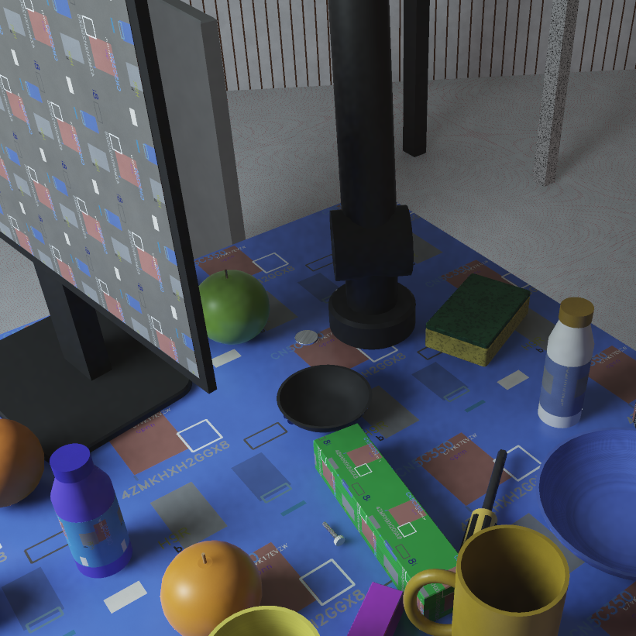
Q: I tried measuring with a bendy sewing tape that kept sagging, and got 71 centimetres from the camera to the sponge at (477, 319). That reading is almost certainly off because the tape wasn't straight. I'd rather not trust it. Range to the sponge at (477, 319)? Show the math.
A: Physical size ≈ 8.0 cm
Opposite edges: (450, 297), (506, 340)
Size in pixels = sqrt((506 - 450)^2 + (340 - 297)^2) = 71 px
Focal length ≈ 860 px
Distance = focal length * physical size / size in pixels = 860 * 8.0 / 71 = 96.9 cm
